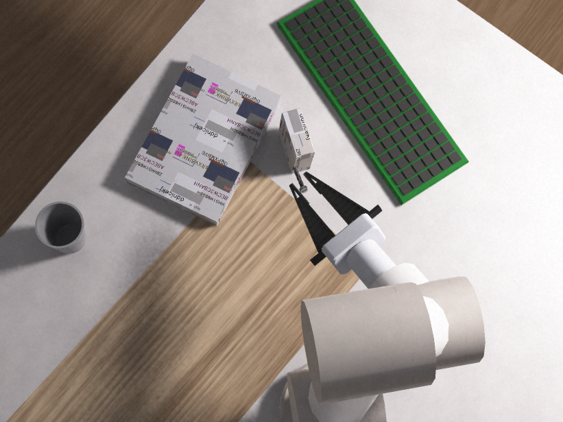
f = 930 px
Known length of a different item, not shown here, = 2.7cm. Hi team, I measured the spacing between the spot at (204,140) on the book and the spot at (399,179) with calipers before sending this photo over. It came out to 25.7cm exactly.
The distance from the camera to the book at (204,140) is 119.4cm.
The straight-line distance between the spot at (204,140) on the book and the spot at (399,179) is 25.7cm.
